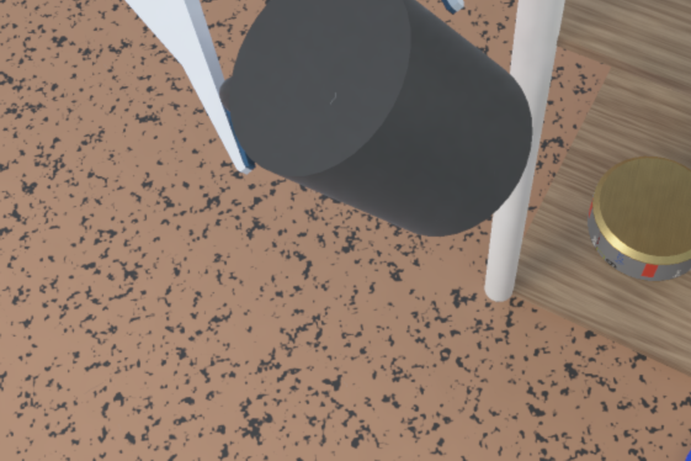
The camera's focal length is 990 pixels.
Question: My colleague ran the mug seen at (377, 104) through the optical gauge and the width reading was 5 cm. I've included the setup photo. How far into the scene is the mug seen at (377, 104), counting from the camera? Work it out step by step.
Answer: Real span = 5.0 cm (given)
Edge pixels: (337, 199), (431, 11)
Span in pixels = √((431 - 337)² + (199 - 11)²) = 210 px
Distance = focal length × real span / span in pixels = 990 × 5.0 / 210 = 23.6 cm
